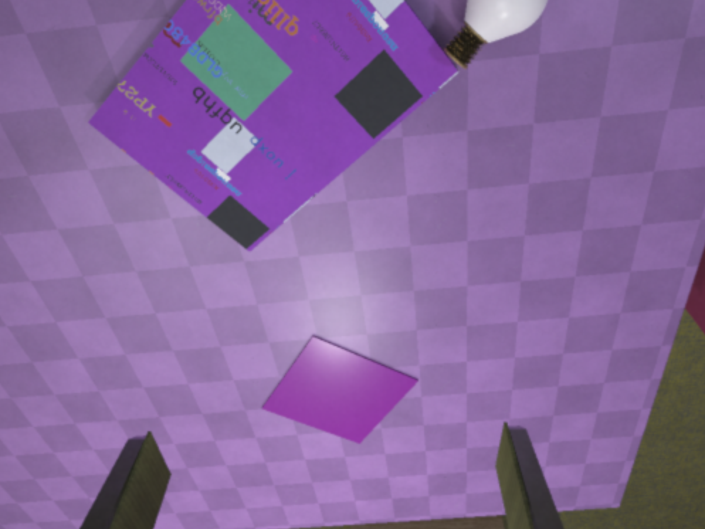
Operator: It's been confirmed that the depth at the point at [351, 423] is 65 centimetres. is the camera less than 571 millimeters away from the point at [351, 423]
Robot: no
